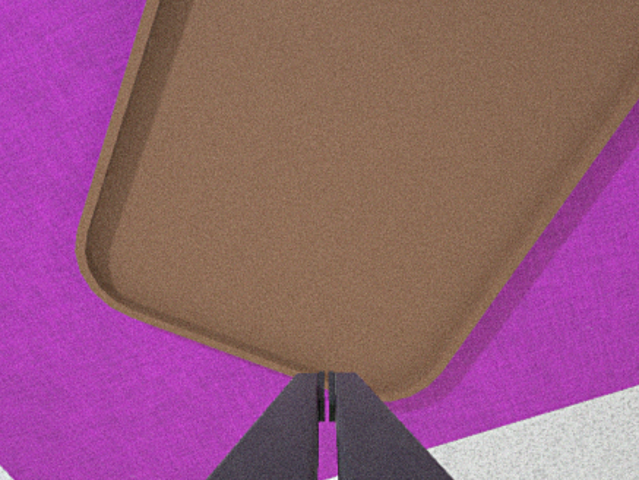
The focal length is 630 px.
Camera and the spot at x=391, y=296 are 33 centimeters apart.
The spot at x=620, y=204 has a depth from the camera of 31 centimeters.
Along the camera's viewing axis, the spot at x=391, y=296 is 33 centimeters out.
